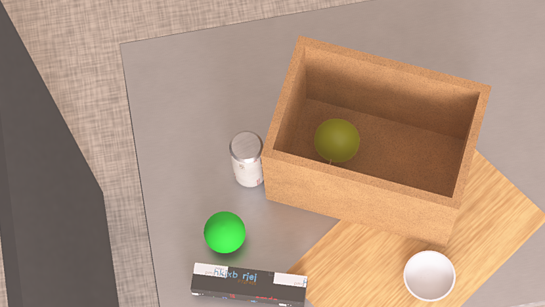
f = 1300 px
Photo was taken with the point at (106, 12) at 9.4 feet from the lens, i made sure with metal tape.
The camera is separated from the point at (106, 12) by 9.4 feet.
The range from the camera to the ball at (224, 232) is 6.1 feet.
